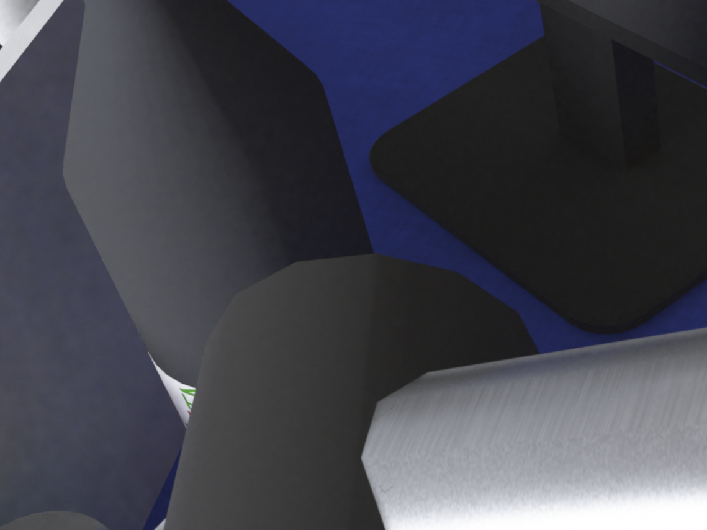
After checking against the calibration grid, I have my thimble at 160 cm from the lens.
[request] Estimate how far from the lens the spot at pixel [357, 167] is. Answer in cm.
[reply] 76.3
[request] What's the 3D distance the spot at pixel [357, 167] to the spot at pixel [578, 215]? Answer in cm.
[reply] 15
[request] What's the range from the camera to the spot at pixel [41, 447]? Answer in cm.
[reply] 52.3
